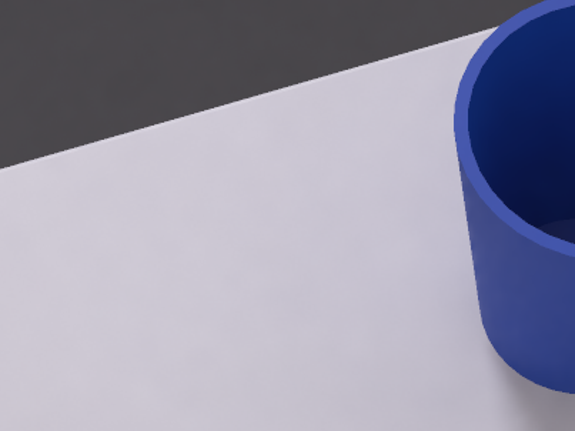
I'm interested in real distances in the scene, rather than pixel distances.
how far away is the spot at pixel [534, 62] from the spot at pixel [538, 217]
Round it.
Close to 6 centimetres.
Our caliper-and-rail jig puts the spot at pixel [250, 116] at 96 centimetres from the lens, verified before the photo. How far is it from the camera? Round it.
According to the information above, 96 centimetres.
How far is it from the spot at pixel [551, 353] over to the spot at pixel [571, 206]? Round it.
I get 5 centimetres.
